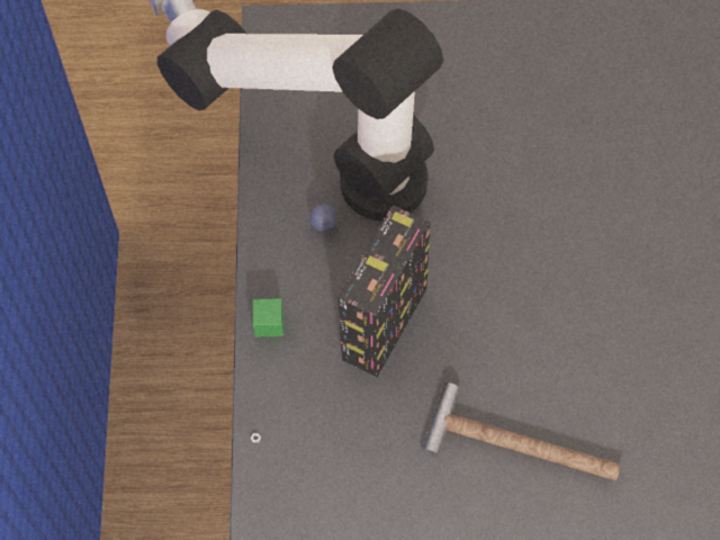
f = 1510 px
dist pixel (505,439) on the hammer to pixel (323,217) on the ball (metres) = 0.45
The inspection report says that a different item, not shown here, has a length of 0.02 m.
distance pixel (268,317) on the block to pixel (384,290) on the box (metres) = 0.25
